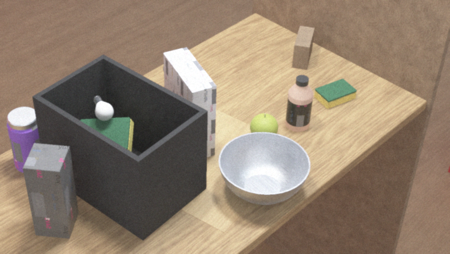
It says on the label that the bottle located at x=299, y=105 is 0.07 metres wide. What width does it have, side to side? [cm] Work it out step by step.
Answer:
True size = 7.0 cm (given)
So the width is 7.0 cm.
